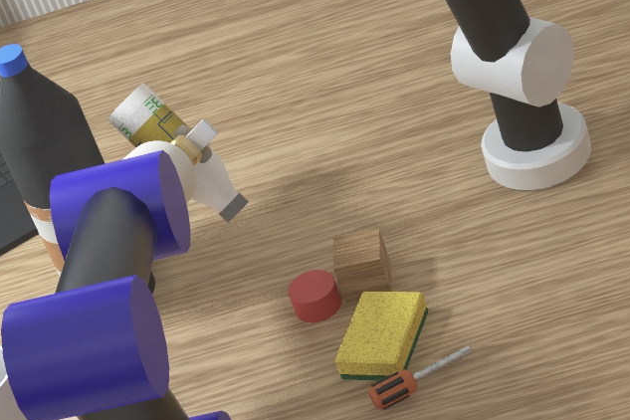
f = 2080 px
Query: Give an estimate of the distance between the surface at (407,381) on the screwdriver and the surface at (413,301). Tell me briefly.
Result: About 0.1m, straight-line.
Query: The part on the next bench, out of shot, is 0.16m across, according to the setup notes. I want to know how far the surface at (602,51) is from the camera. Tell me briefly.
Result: I'd say 2.23m.
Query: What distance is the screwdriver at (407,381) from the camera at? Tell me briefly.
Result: It's 1.89m away.
